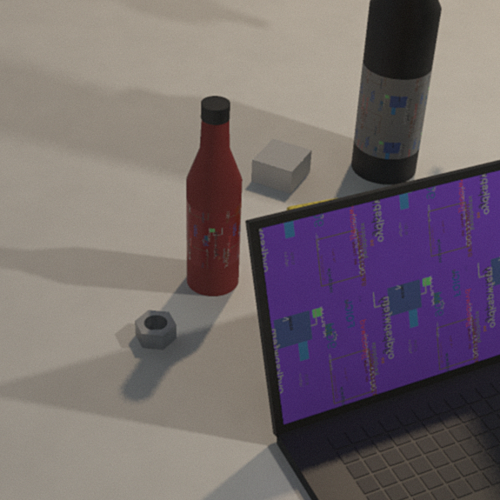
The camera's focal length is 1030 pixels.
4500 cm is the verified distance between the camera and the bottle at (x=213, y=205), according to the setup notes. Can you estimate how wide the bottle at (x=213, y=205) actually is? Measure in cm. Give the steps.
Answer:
4500 cm can't be right, so I'll go by the picture.
Distance ≈ 108.7 cm
Edges: (186, 196), (241, 196)
Size in pixels = 241 - 186 = 55 px
Actual size = distance · size in pixels / focal length = 108.7 · 55 / 1030 = 5.8 cm
